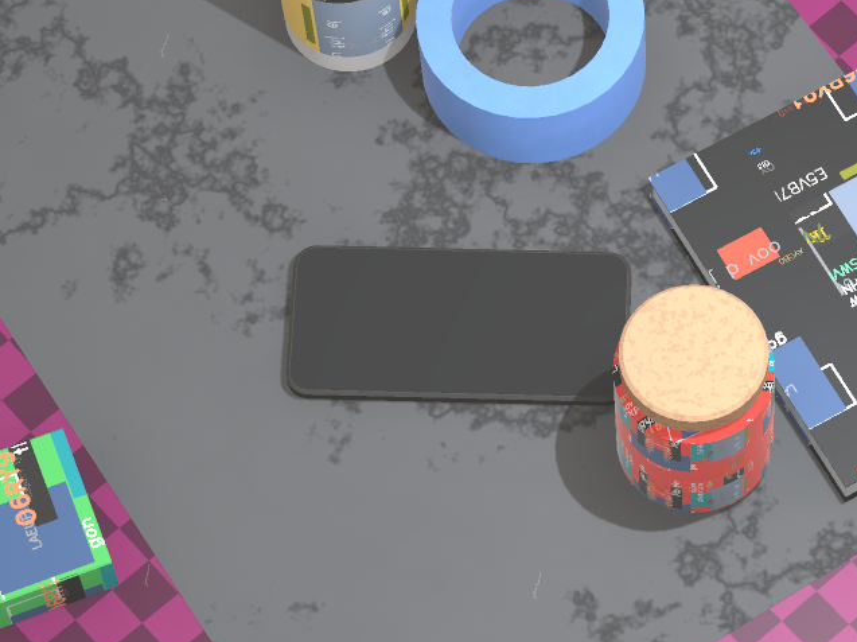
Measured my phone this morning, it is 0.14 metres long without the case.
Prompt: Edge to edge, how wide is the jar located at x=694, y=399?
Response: About 0.07 metres across.

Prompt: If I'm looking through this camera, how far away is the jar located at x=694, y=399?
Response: The camera is 2.11 metres from the jar located at x=694, y=399.

